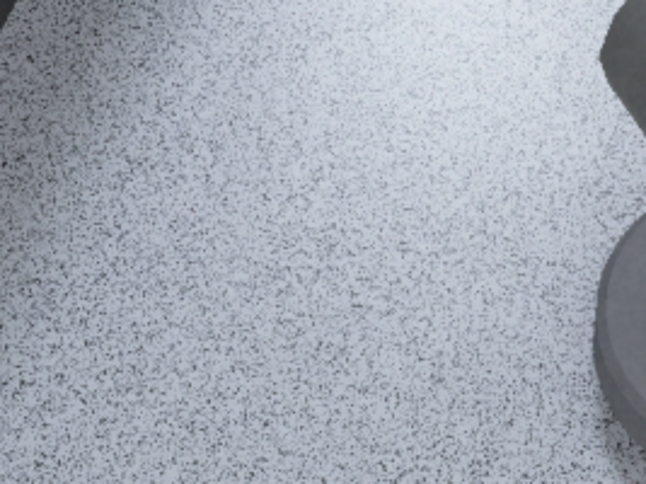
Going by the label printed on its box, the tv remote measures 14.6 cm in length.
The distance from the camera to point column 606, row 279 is 99 cm.
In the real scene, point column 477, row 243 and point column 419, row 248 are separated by 2.4 cm, point to point.
